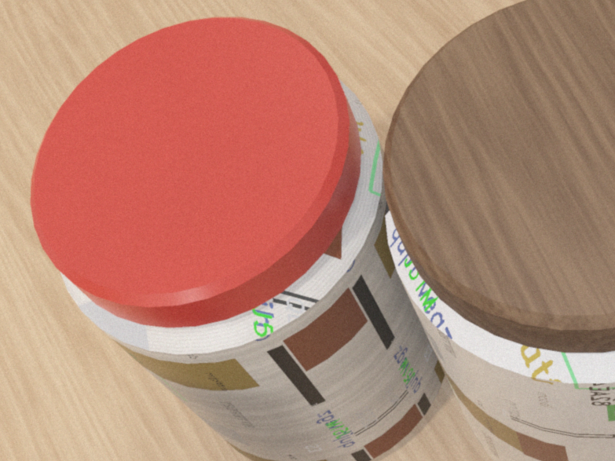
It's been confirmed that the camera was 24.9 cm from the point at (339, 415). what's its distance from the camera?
24.9 cm.
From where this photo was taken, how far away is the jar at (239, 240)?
The depth is 19.7 cm.
